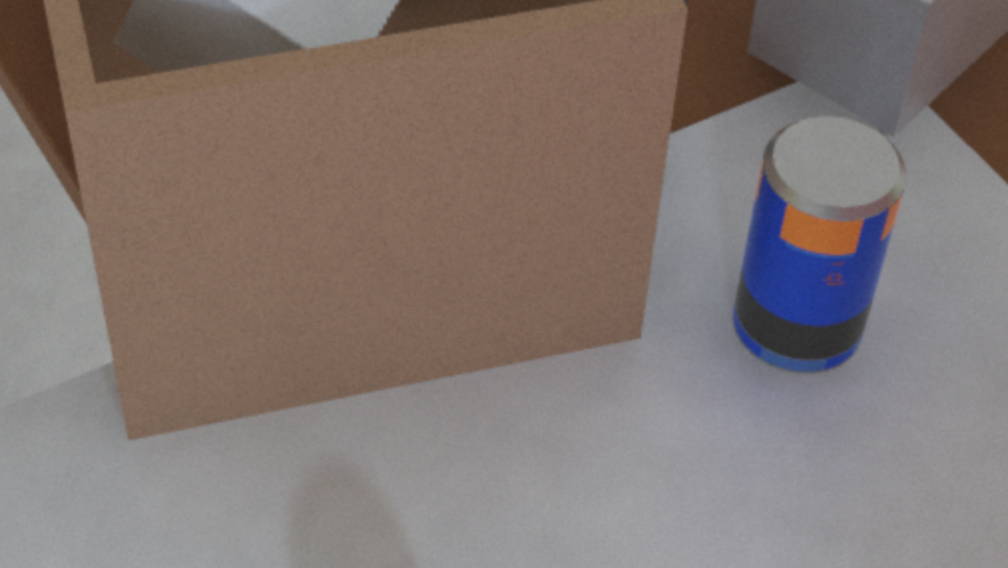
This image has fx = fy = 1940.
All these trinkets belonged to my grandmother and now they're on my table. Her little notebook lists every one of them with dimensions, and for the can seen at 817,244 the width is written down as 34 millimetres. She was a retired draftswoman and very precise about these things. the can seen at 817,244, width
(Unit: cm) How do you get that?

Real size = 3.4 cm, as given
No estimate is needed, so the answer is 3.4 cm.
